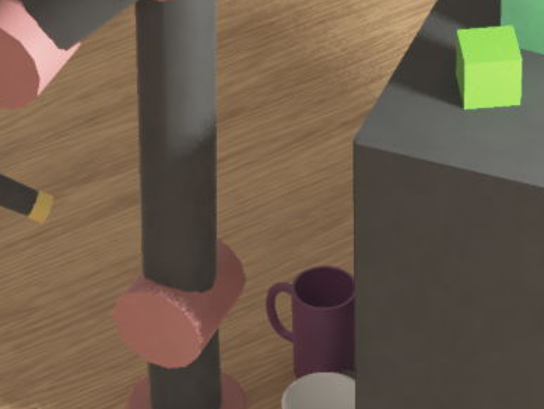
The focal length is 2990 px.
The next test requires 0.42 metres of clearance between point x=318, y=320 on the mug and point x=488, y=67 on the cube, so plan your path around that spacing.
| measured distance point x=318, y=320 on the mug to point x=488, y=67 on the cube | 0.48 metres |
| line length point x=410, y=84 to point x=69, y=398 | 0.61 metres |
